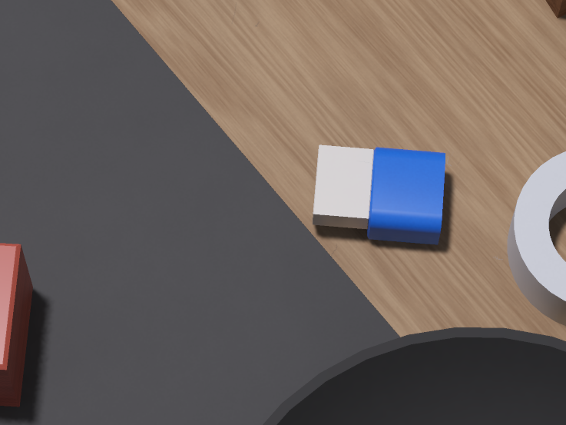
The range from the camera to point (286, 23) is 67cm.
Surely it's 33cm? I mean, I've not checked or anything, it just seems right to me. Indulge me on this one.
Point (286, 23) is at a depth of 67cm.
